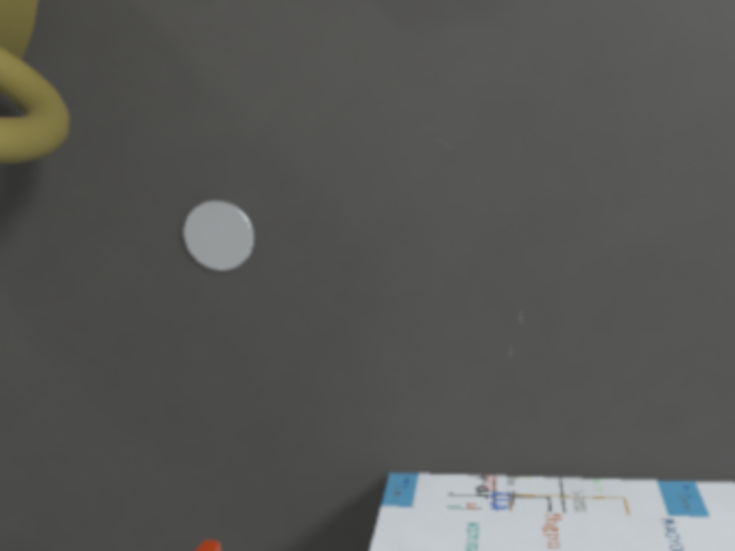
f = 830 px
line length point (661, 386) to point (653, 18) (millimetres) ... 104
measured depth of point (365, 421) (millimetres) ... 258
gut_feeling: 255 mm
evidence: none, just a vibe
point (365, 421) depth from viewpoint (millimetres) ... 258
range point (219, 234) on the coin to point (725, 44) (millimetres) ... 148
